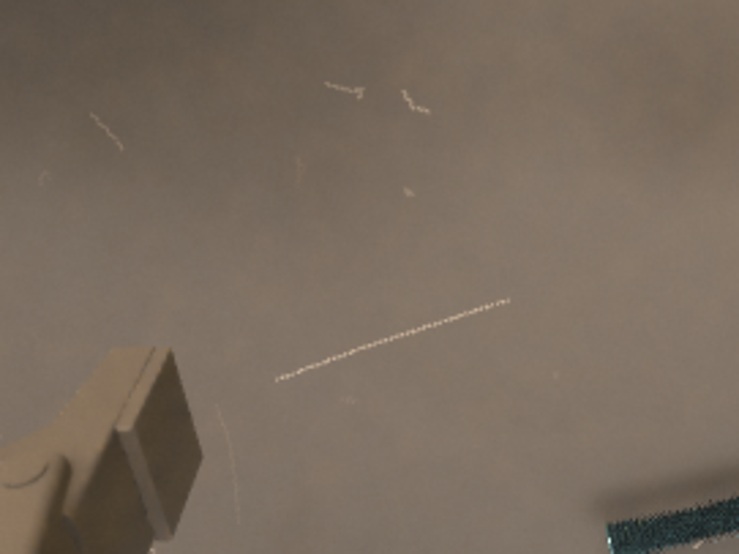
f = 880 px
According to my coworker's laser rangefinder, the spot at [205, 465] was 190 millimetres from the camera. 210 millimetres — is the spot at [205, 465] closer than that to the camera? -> yes
